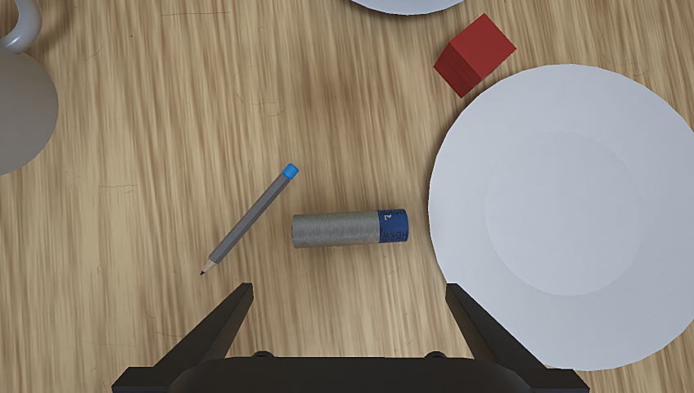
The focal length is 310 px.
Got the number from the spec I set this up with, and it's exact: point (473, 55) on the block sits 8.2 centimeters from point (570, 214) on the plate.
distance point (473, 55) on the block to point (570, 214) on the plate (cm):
8.2
